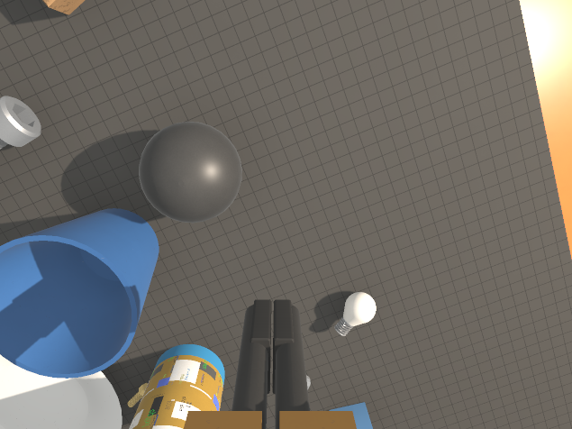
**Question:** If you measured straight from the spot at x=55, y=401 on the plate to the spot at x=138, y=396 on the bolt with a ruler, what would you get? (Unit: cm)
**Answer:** About 7.3cm, straight-line.

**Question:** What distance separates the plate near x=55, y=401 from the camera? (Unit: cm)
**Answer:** 35.1cm.

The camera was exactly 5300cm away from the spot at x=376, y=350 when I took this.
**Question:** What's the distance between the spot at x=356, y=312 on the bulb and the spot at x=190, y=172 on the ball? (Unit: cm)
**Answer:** Straight line: 17cm.

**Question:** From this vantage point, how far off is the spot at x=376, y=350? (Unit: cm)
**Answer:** About 35.3cm, going by the photo. Is 5300cm a typo?

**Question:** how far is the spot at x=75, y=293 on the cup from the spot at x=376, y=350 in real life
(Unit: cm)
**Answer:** Somewhere around 24.9cm.

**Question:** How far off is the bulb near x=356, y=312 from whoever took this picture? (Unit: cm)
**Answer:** Approximately 31.5cm.

